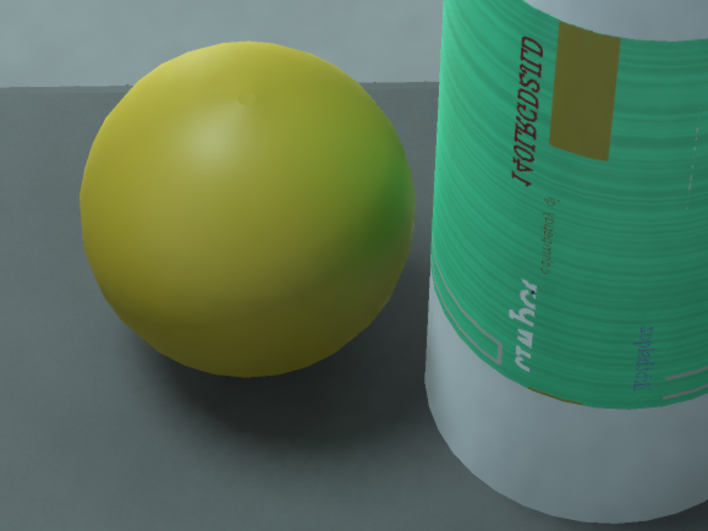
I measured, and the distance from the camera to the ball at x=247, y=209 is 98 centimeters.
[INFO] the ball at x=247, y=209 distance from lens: 98 centimeters
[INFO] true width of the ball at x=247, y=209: 8.6 centimeters
